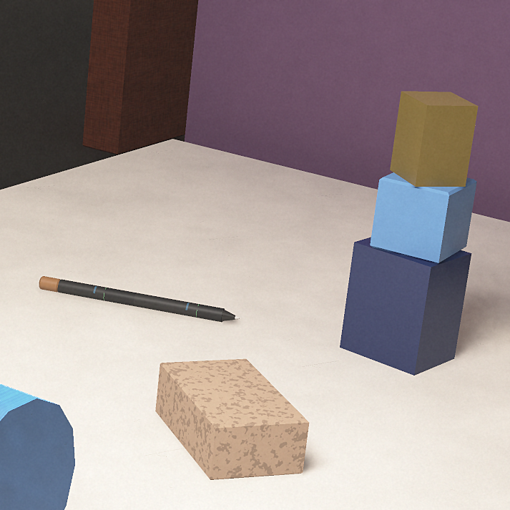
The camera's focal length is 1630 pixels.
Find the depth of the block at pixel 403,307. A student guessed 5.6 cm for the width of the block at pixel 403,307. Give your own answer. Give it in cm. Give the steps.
True size ~ 6.7 cm
Edge pixels: (346, 299), (461, 316)
Size in the image = sqrt((461 - 346)**2 + (316 - 299)**2) = 116 px
Distance from the camera = focal length * true size / size in the image = 1630 * 6.7 / 116 = 94.1 cm
